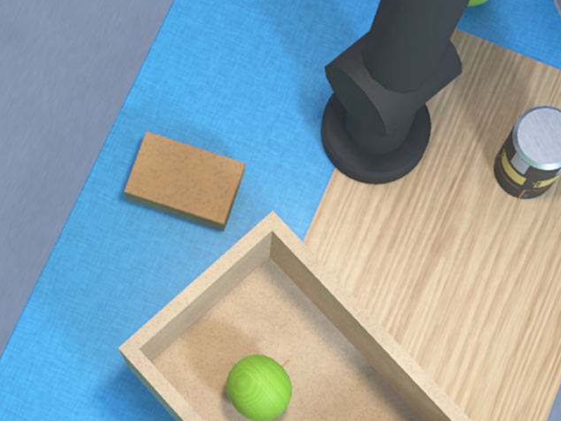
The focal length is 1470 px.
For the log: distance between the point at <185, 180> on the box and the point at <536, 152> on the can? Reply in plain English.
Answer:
Somewhere around 0.36 metres.
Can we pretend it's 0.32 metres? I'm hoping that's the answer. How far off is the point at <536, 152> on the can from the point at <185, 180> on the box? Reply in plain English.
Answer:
It comes to 0.36 metres.
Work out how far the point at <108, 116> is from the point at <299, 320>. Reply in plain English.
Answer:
Roughly 1 metre.
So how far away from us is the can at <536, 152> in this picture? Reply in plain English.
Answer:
Maybe 1.46 metres.
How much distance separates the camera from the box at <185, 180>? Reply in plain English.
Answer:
Looks like 1.53 metres.
